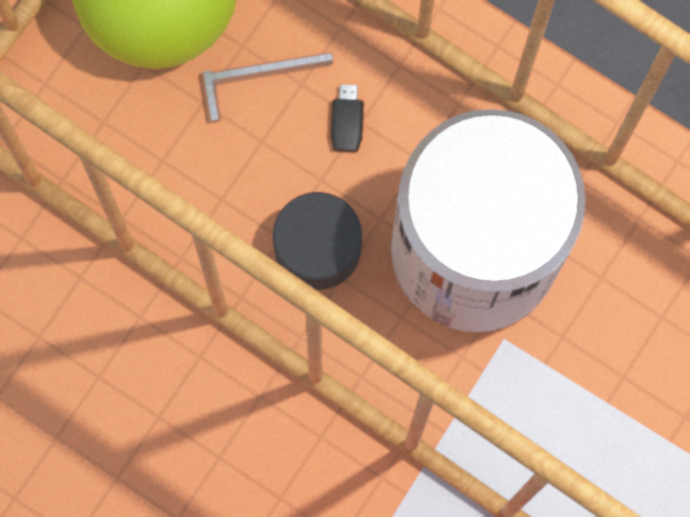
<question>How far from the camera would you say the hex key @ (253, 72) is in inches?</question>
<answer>39.7 inches.</answer>
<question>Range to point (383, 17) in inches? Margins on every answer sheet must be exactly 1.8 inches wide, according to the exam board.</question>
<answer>39.8 inches.</answer>
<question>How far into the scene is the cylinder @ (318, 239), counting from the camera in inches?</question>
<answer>38.2 inches.</answer>
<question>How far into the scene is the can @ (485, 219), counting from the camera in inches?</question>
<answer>35 inches.</answer>
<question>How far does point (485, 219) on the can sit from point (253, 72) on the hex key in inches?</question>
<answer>6.6 inches.</answer>
